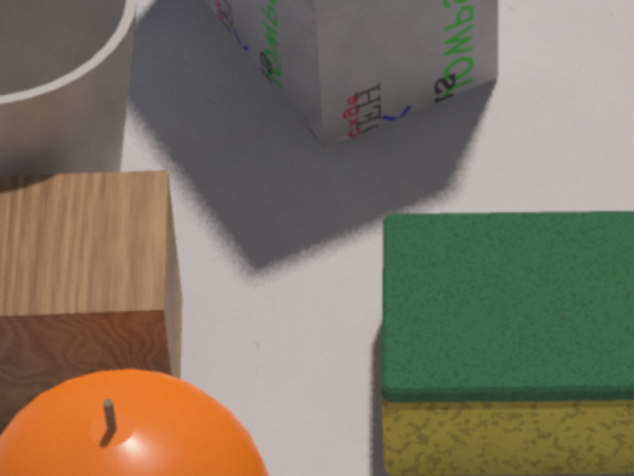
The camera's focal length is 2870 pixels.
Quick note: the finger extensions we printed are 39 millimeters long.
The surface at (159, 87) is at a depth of 910 millimeters.
